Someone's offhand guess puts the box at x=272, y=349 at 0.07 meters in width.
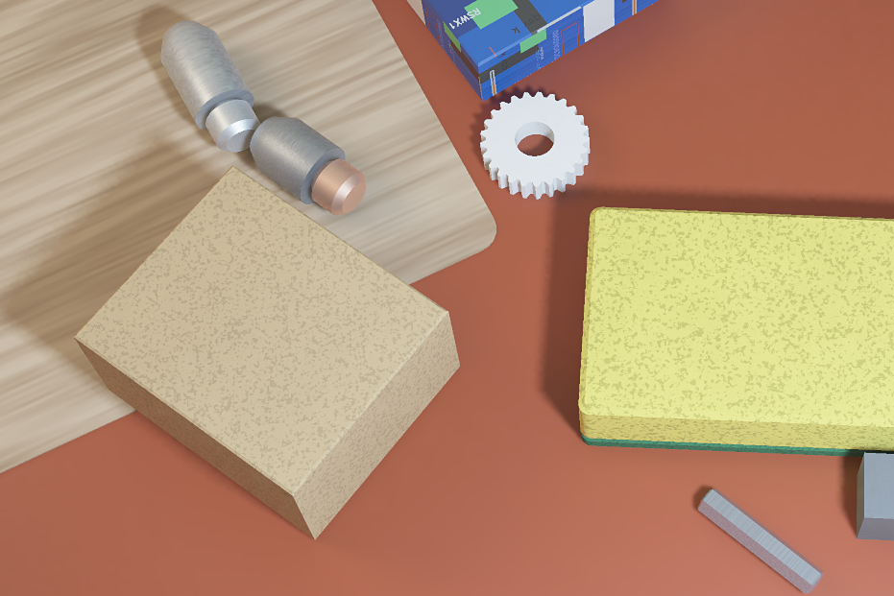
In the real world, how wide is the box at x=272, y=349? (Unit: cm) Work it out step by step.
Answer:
Distance from the camera ≈ 60.5 cm
Endpoints: (149, 256), (398, 438)
Apparent size = sqrt((398 - 149)^2 + (438 - 256)^2) = 308 px
Focal length ≈ 1890 px
True size = distance from the camera * apparent size / focal length = 60.5 * 308 / 1890 = 9.9 cm
